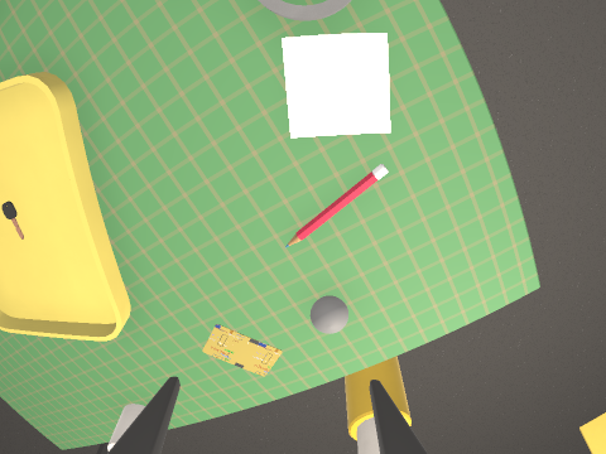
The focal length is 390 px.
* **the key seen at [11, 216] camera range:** 14.5 inches
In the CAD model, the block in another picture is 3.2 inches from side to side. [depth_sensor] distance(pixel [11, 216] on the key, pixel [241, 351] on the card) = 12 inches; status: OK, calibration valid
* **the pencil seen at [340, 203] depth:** 12.9 inches
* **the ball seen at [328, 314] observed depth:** 13.8 inches
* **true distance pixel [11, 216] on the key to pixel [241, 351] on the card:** 12 inches
